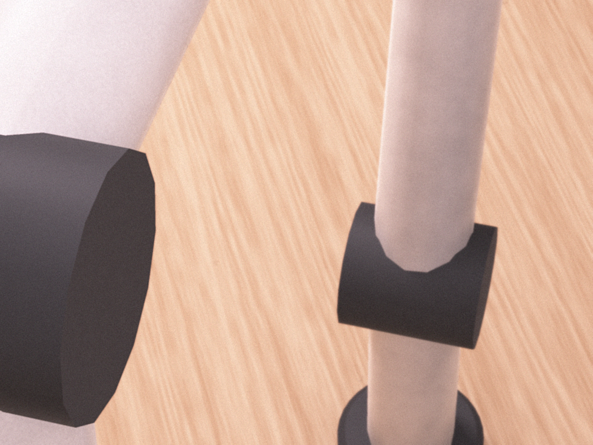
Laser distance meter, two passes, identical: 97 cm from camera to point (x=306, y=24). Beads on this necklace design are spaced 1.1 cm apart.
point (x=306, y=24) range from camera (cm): 97
